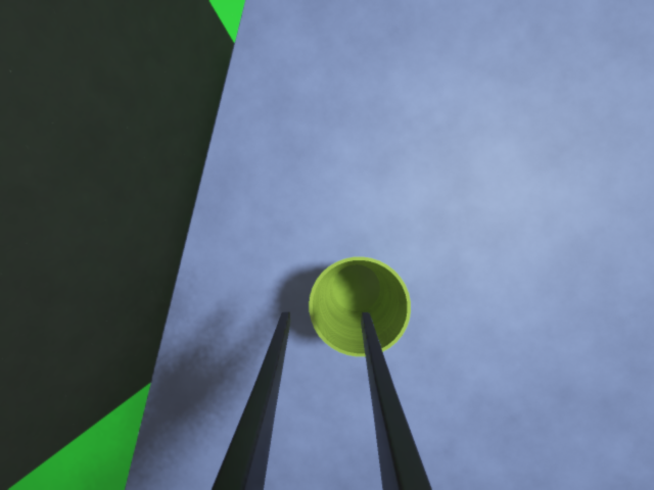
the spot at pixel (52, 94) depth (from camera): 415 millimeters.
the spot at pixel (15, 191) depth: 404 millimeters.
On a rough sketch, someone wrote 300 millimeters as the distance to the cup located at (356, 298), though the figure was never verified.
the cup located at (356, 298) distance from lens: 322 millimeters.
